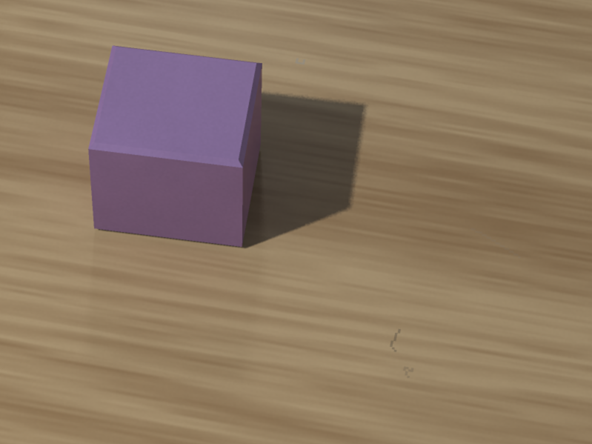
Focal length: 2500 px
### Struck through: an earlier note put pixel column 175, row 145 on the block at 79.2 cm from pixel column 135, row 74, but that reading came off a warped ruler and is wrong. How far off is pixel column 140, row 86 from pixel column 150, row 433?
The direct distance between pixel column 150, row 433 and pixel column 140, row 86 works out to 8 cm.

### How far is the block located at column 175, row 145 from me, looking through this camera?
The camera depth at the block located at column 175, row 145 is 56.6 cm.

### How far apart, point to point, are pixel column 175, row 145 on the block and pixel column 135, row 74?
Taking depth into account, pixel column 175, row 145 on the block and pixel column 135, row 74 are 2.3 cm apart.

